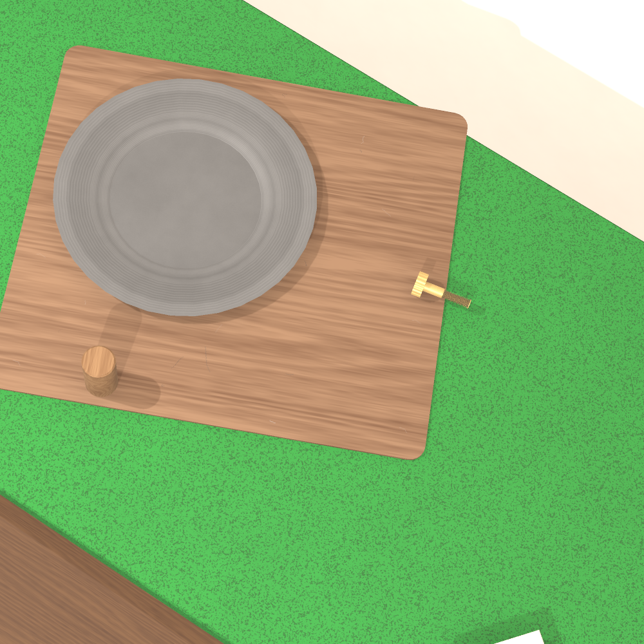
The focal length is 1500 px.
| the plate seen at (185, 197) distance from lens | 1.47 m |
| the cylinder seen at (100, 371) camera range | 1.34 m |
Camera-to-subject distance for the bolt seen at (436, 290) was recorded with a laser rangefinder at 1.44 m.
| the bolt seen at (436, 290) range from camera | 1.44 m |
